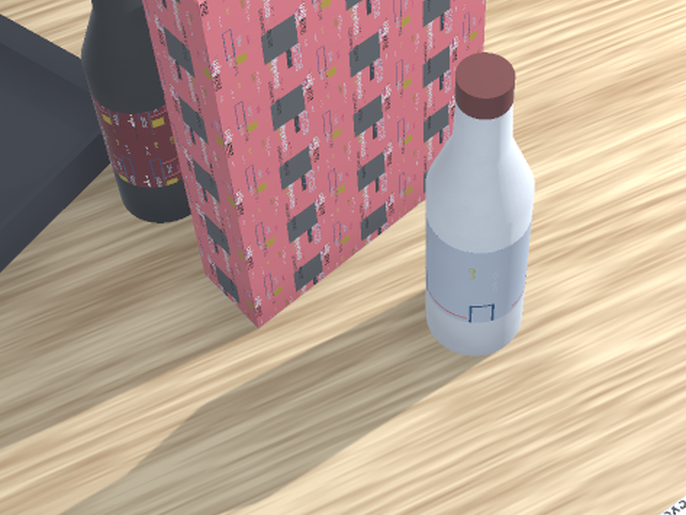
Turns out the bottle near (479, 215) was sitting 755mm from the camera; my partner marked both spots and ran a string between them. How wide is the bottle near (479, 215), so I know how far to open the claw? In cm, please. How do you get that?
Distance ≈ 75.5 cm (as stated)
Edges: (427, 203), (532, 203)
Apparent size = 532 - 427 = 105 px
Focal length ≈ 1400 px
Actual size = distance × apparent size / focal length = 75.5 × 105 / 1400 = 5.7 cm
